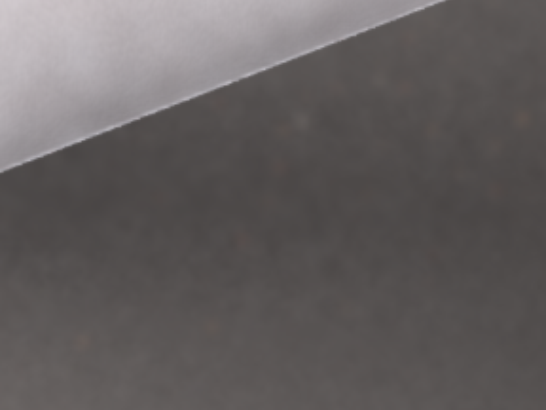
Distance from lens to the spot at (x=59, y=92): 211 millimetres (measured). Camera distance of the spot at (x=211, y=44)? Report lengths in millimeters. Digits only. 231
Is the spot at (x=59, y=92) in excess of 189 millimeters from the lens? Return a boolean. True
